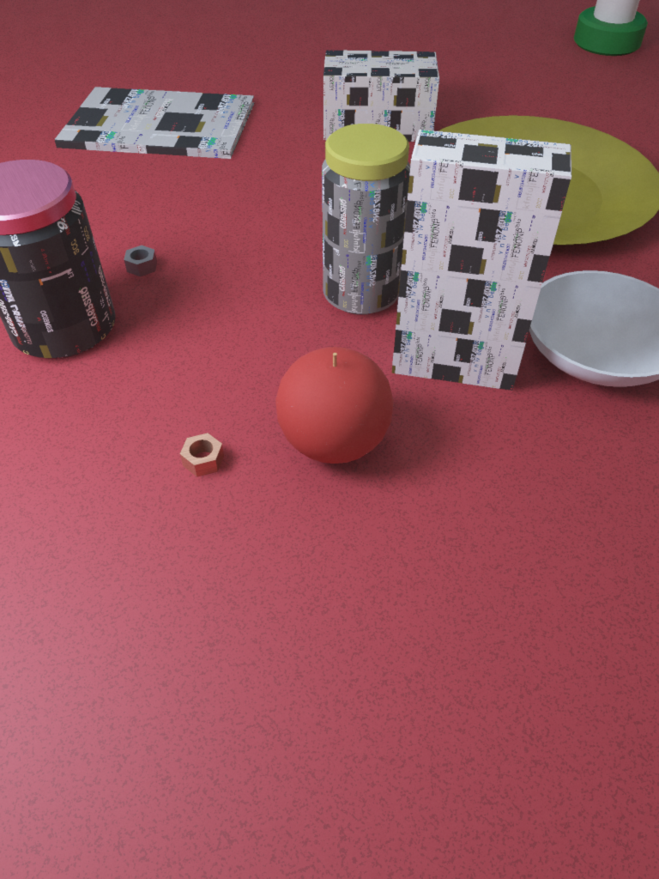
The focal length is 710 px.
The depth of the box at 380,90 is 76.7 cm.
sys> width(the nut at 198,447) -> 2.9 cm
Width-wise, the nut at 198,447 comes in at 2.9 cm.
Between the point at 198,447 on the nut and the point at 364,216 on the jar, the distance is 21.4 cm.
